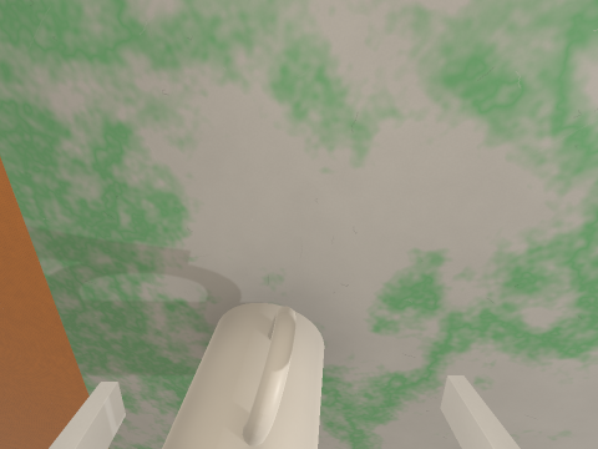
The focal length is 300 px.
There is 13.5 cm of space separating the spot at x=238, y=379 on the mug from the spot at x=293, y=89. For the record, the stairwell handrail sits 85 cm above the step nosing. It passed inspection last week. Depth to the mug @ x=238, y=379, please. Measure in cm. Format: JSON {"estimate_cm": 14.6}
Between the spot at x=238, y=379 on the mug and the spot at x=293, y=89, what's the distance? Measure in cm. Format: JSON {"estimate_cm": 13.5}
